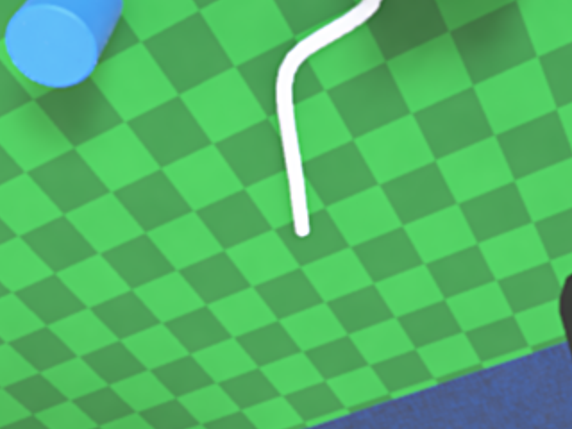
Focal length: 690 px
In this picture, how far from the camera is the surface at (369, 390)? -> 46.2 cm
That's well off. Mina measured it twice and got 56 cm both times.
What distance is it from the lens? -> 56 cm
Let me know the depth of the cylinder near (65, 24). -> 30.2 cm
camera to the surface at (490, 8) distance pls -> 36.5 cm
